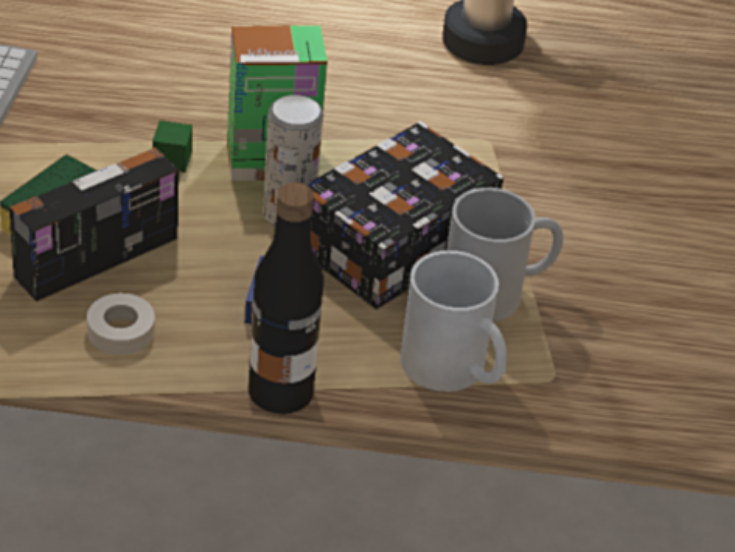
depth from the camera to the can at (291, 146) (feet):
5.7
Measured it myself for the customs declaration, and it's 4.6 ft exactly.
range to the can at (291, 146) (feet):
4.6
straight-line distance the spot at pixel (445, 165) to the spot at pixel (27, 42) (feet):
1.4
